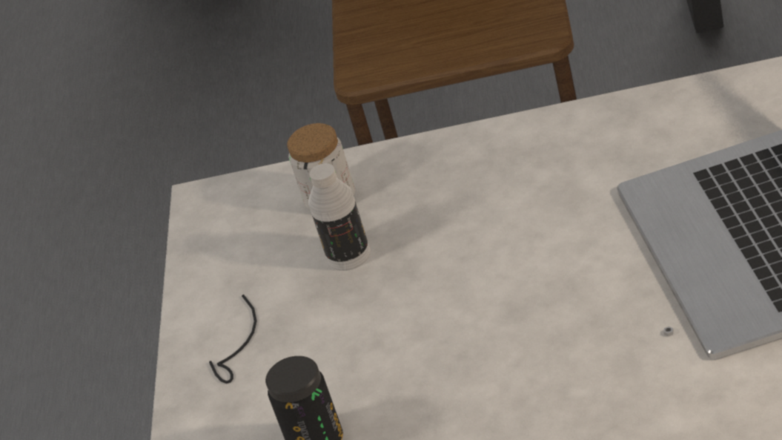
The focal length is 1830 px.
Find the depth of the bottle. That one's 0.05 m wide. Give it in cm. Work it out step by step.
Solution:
Physical size ~ 5.0 cm (from the question)
Edges: (315, 223), (357, 209)
Size in pixels = sqrt((357 - 315)**2 + (223 - 209)**2) = 44 px
Distance from the camera = focal length * physical size / size in pixels = 1830 * 5.0 / 44 = 208.0 cm
